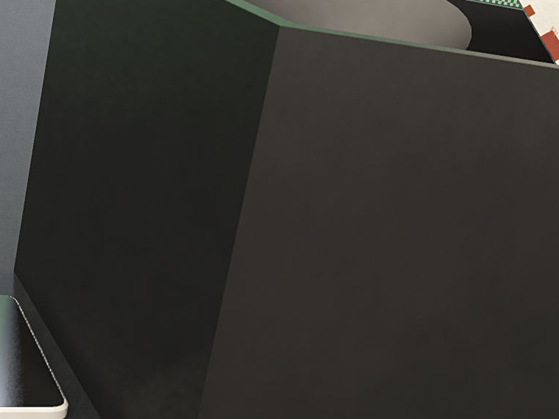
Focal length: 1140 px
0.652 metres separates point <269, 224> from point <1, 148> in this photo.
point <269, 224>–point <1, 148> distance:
0.652 metres
